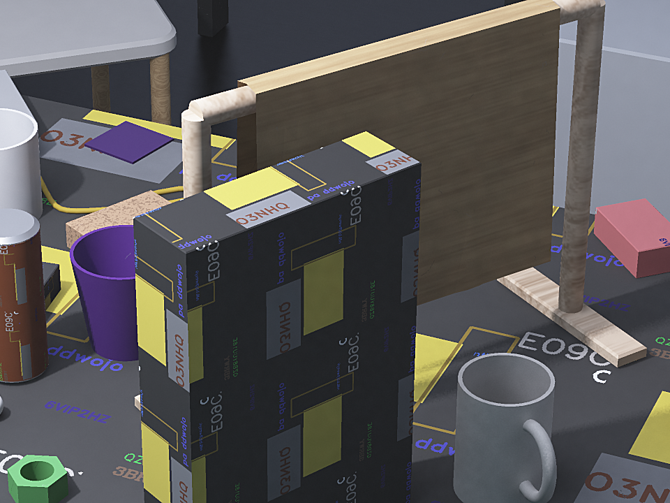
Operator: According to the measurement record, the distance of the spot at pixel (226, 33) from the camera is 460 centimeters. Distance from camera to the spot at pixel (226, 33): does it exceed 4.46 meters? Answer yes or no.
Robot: Yes.
